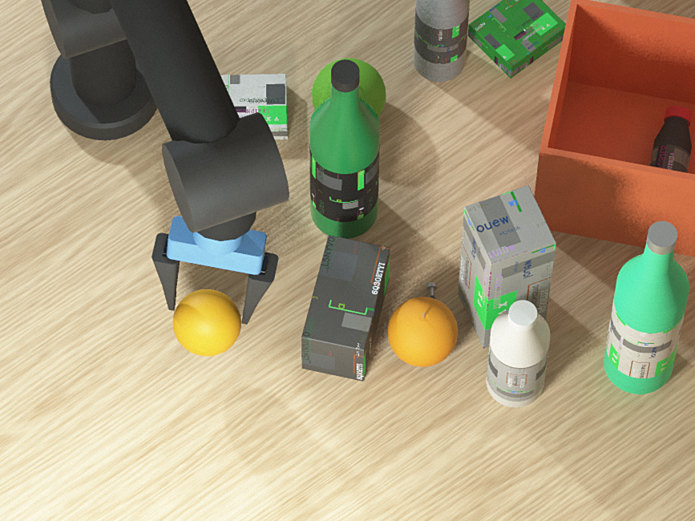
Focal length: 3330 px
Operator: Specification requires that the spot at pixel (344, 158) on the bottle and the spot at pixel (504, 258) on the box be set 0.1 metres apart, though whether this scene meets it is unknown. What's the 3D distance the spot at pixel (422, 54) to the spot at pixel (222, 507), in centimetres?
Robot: 58 cm
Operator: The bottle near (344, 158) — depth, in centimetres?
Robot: 356 cm
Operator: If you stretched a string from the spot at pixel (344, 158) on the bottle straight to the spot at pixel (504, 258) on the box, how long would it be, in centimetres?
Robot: 21 cm
